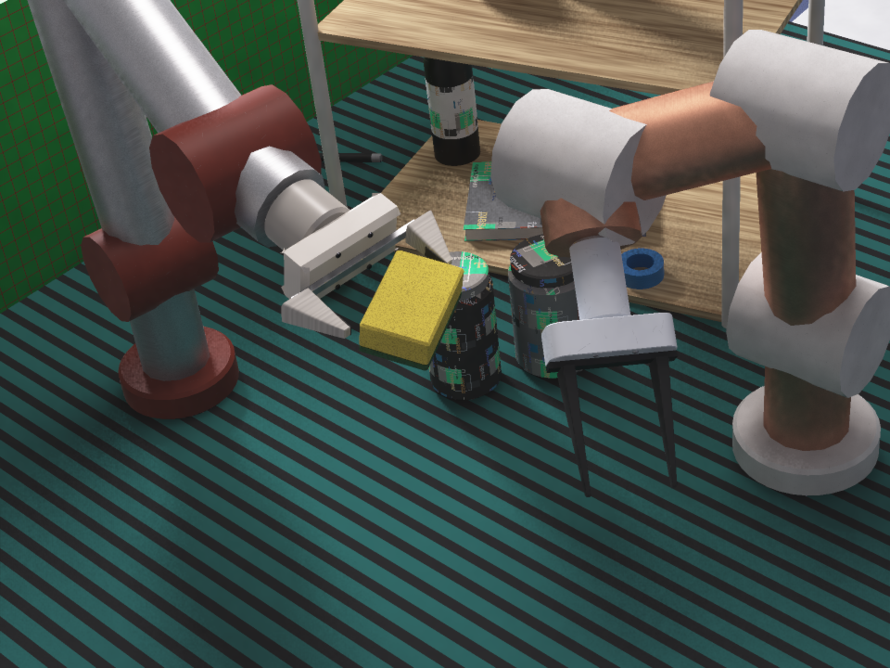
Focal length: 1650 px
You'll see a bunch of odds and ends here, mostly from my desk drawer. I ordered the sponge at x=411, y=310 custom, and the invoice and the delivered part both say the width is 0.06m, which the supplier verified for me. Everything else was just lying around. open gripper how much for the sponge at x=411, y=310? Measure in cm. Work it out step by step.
True size = 6.0 cm, as given
There's nothing to calculate: the width is 6.0 cm.
